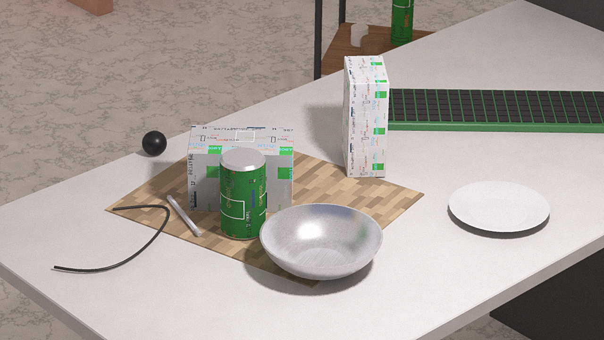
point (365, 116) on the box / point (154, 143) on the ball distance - 0.34 m
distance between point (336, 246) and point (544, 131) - 0.51 m
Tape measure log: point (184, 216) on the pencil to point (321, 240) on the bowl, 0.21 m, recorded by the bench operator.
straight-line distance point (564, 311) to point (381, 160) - 0.97 m
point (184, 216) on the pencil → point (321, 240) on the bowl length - 0.21 m
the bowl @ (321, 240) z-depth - 2.35 m
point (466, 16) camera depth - 4.89 m
